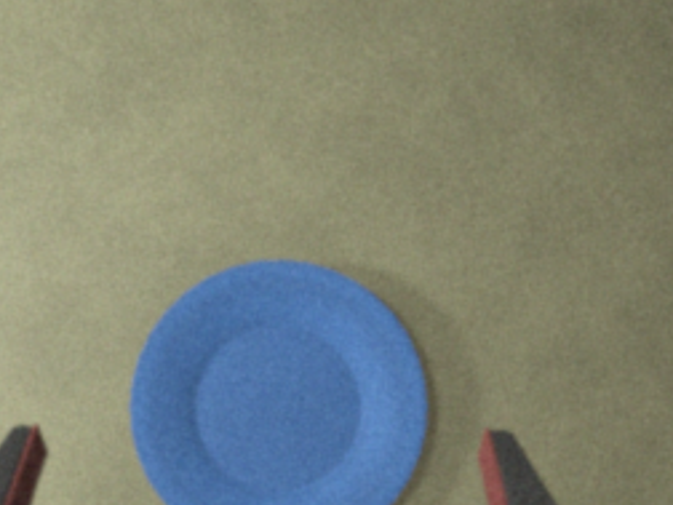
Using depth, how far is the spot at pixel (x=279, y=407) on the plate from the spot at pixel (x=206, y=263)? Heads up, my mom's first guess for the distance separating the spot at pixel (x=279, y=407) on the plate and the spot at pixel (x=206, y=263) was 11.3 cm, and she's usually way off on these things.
About 10.2 cm.
